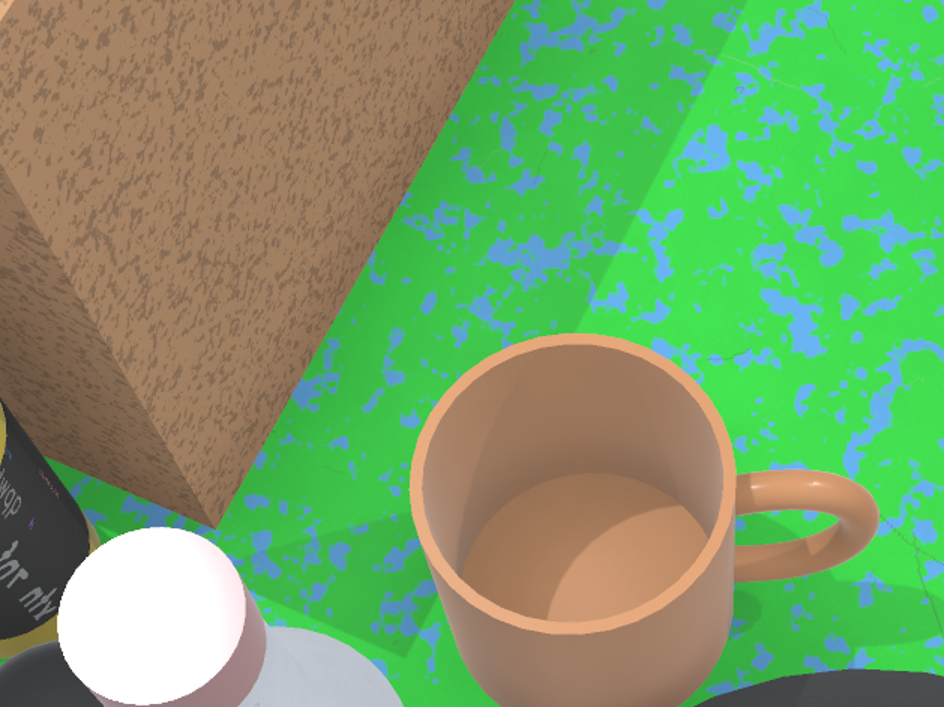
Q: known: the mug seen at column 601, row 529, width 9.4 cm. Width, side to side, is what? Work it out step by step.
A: Real span = 9.4 cm (from the question)
So the width is 9.4 cm.
